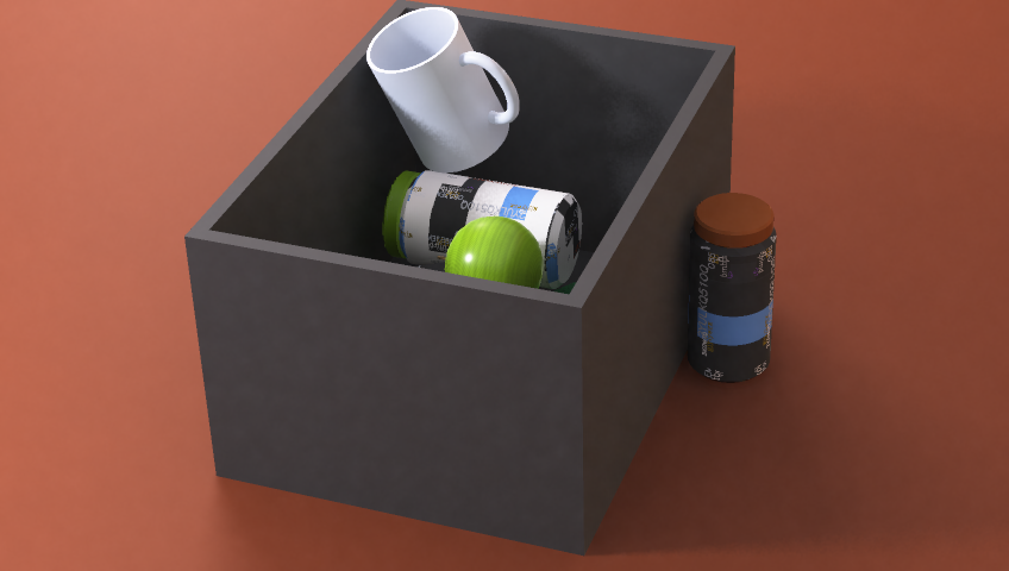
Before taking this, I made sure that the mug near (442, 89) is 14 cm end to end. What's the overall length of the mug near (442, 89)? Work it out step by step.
Actual size ≈ 14.0 cm (given)
No estimate is needed, so the answer is 14.0 cm.
